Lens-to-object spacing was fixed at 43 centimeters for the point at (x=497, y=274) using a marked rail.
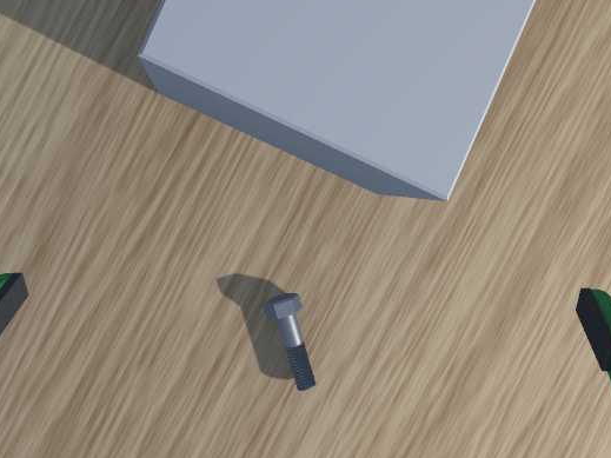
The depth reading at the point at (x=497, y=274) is 43 centimeters.
